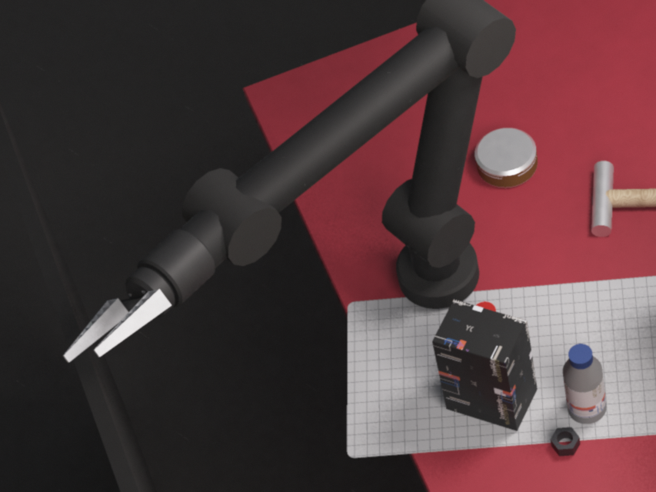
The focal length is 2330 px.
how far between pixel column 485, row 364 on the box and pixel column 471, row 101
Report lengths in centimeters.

33 cm

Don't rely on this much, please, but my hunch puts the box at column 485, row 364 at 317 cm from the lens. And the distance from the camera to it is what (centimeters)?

288 cm

